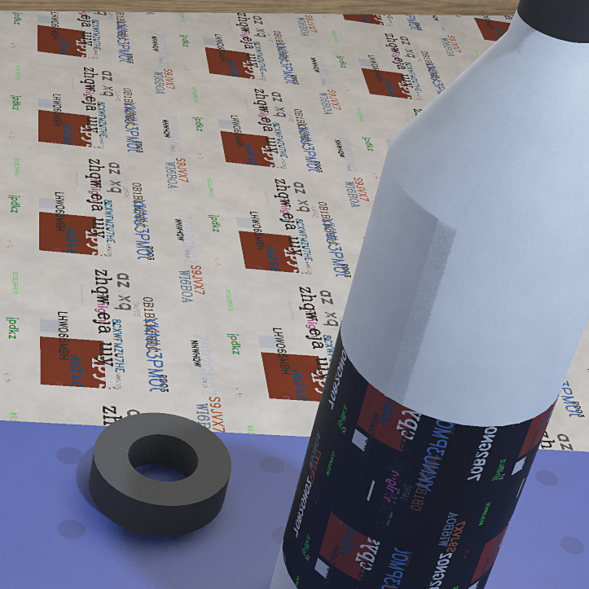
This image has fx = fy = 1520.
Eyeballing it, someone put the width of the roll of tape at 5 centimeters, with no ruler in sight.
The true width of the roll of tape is 6 centimeters.
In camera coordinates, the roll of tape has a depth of 67 centimeters.
